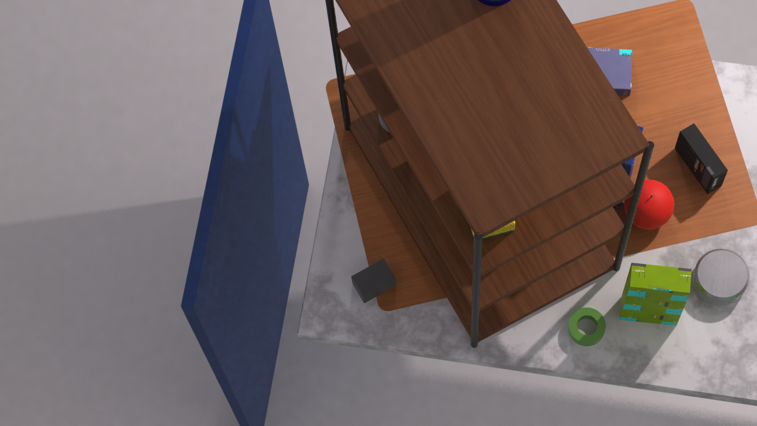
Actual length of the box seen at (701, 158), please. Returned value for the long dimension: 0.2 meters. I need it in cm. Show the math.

Actual span = 20.0 cm, as given
No estimate is needed, so the answer is 20.0 cm.
